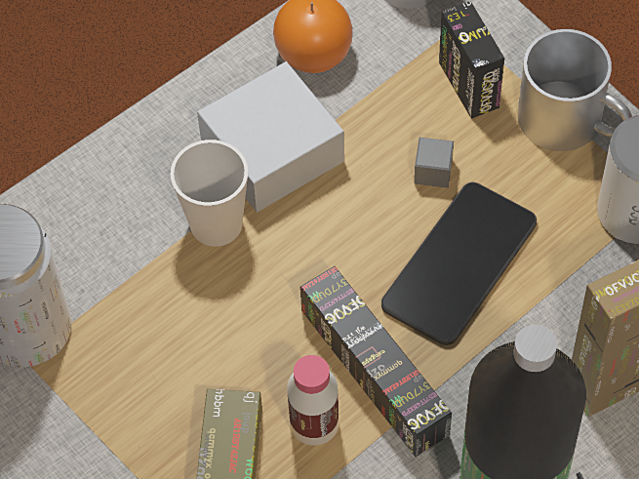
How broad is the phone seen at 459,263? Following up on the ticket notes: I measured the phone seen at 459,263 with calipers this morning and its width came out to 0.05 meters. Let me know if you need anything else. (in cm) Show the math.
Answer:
Physical size ≈ 5.0 cm (your figure)
There's nothing to calculate: the width is 5.0 cm.
